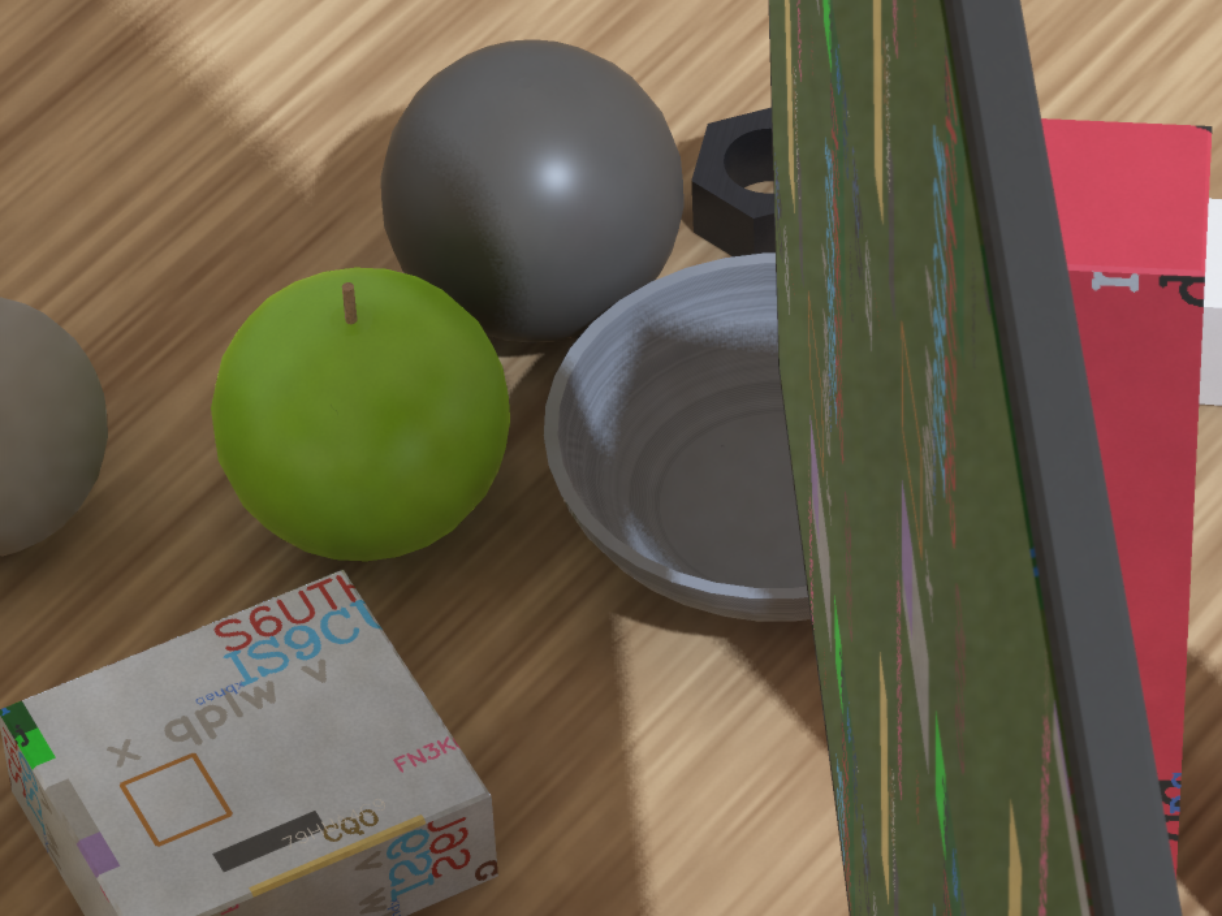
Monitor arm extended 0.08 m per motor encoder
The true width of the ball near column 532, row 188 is 0.07 m.
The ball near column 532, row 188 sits 1.29 m from the camera.
